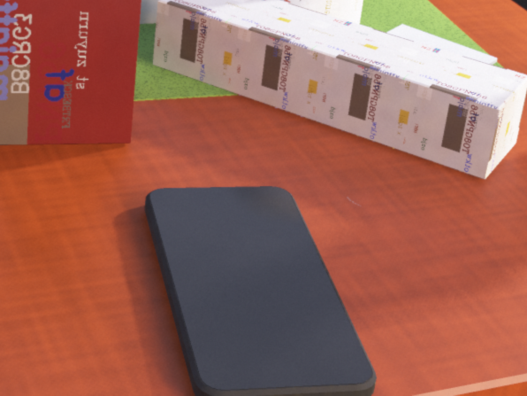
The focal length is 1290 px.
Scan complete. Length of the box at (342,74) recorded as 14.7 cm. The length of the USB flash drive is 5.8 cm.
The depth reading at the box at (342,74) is 48.2 cm.
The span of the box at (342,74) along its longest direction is 14.7 cm.
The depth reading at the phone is 38 cm.
